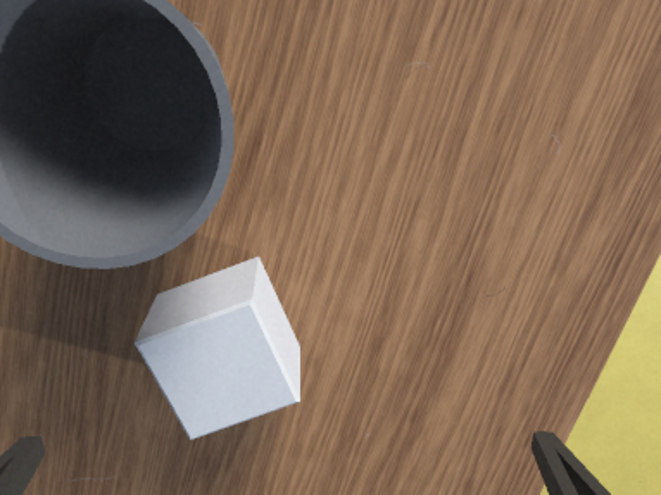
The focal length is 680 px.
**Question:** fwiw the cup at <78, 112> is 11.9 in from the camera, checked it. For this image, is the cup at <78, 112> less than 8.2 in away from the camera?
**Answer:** no

